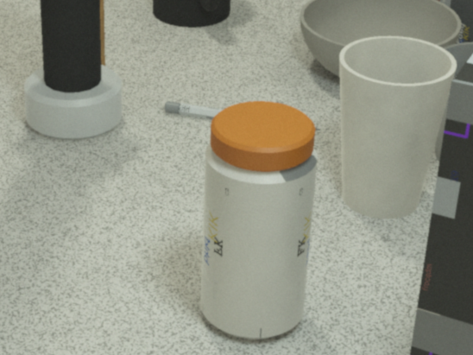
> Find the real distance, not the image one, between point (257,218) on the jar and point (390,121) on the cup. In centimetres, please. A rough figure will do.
16 centimetres
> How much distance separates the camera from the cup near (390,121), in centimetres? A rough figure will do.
76 centimetres
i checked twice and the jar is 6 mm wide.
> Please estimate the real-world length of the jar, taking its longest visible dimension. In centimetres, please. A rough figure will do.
14 centimetres
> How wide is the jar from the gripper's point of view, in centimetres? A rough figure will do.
It looks closer to 6 centimetres, so I'd double-check that 6 mm.
